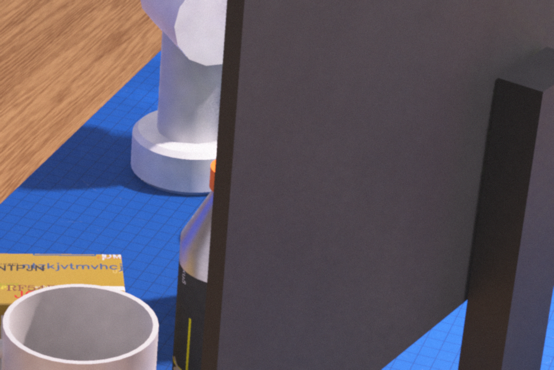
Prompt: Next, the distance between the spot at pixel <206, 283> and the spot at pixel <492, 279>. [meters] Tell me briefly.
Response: Around 0.201 meters.

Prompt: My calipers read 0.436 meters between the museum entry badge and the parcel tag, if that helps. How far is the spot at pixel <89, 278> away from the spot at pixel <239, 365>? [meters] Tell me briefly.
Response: roughly 0.354 meters

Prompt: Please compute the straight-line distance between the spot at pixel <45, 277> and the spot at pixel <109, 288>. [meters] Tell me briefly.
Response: Around 0.063 meters.

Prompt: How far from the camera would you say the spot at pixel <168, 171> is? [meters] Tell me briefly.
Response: The camera is 1.453 meters from the spot at pixel <168, 171>.

